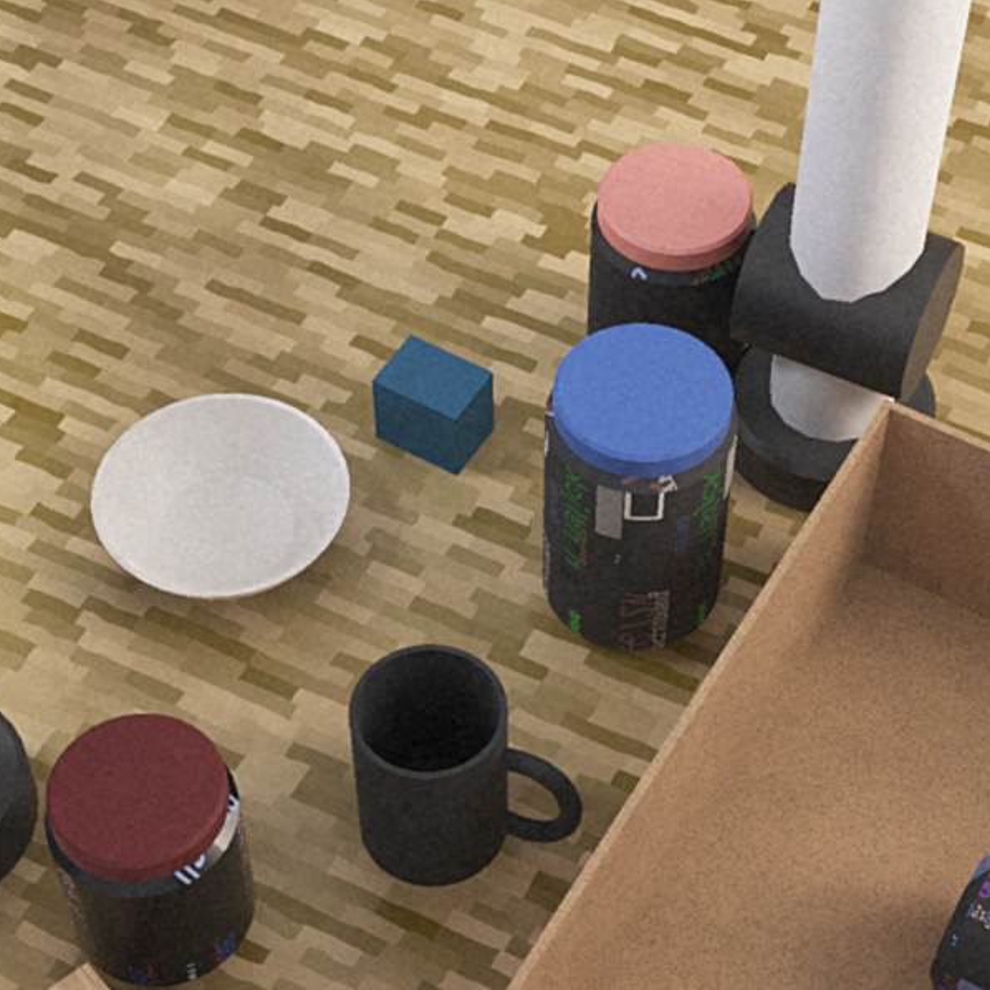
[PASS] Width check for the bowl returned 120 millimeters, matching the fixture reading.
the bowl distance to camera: 1183 millimeters.
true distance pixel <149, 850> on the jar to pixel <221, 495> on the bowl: 270 millimeters.
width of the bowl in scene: 120 millimeters.
